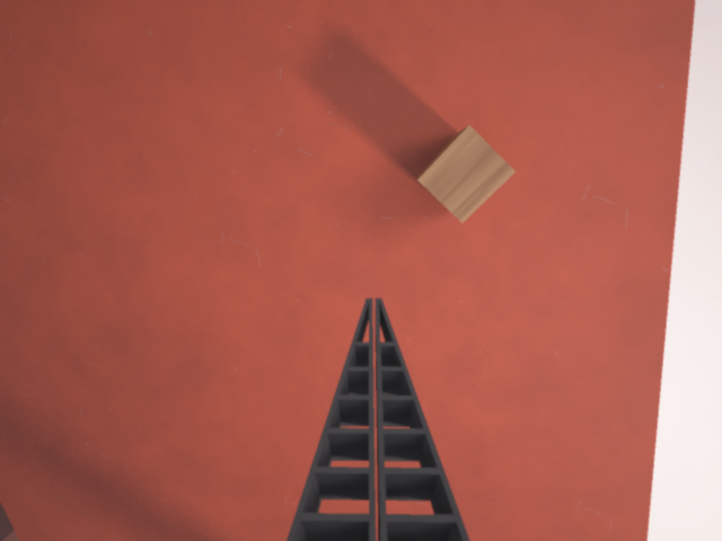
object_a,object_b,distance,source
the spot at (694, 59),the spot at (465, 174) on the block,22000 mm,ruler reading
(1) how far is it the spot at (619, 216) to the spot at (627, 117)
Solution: 70 mm
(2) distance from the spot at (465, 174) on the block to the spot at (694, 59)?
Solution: It looks closer to 959 mm, so I'd double-check that 22000 mm.
